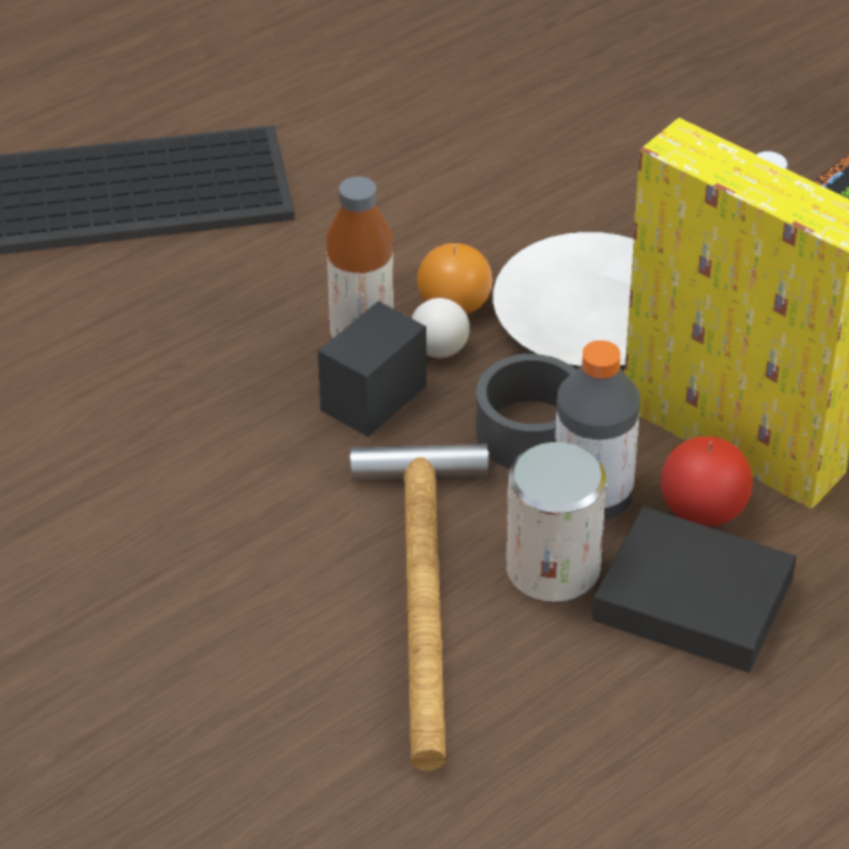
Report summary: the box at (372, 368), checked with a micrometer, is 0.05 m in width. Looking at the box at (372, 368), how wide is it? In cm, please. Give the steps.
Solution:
Real size ≈ 5.0 cm, as given
So the width is 5.0 cm.
